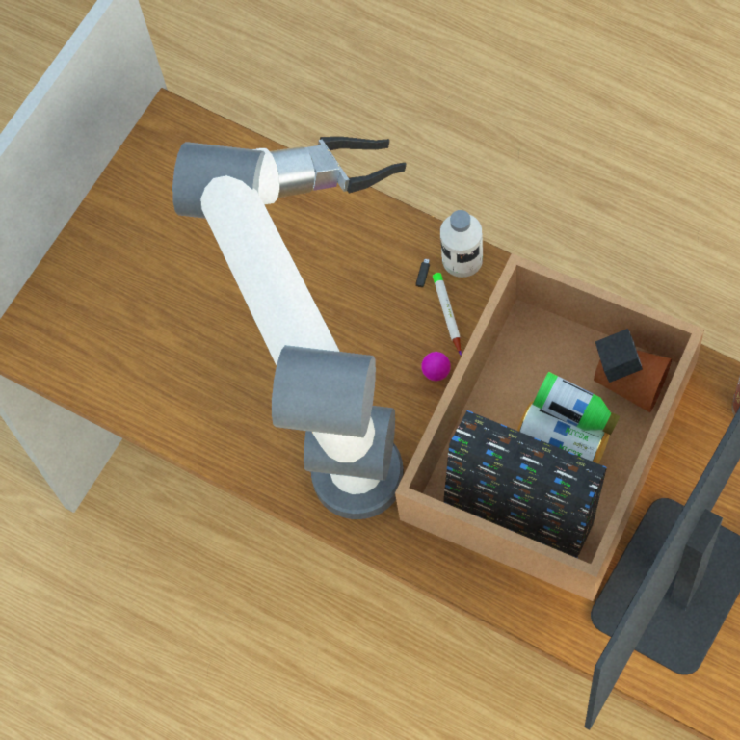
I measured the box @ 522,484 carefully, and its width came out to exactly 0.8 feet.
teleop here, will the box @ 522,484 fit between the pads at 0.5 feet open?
Nope.
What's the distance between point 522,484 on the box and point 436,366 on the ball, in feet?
Approximately 1 foot.
